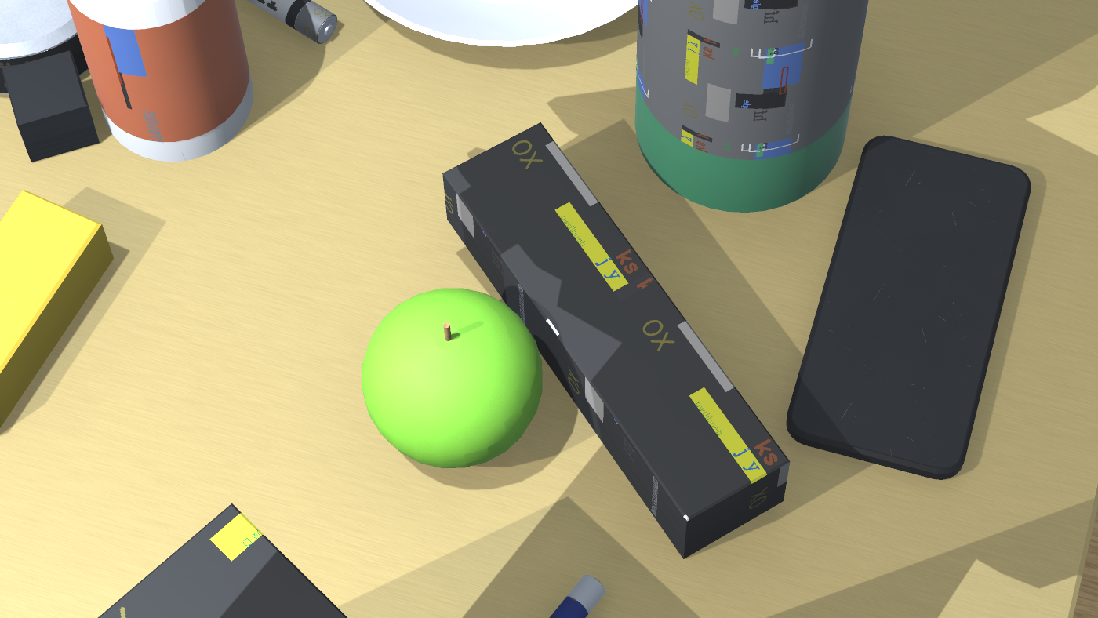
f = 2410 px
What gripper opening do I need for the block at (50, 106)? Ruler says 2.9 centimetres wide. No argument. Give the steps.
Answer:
Physical size: about 2.9 cm (your figure)
No estimate is needed, so the answer is 2.9 cm.
